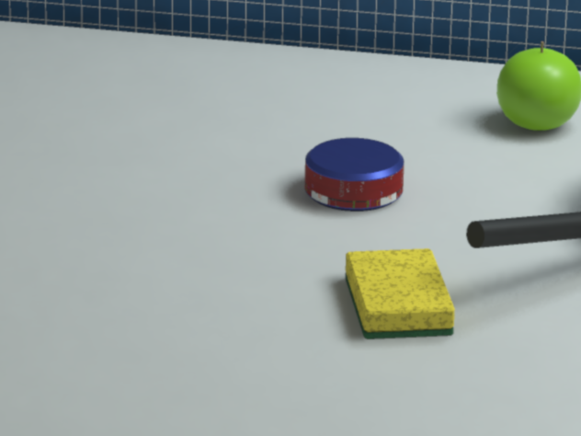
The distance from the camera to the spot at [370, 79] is 2.54 metres.
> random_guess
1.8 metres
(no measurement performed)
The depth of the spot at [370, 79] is 2.54 metres.
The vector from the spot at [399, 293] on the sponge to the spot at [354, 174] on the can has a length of 0.2 metres.
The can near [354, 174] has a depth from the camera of 2.25 metres.
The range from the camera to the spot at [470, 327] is 2.08 metres.
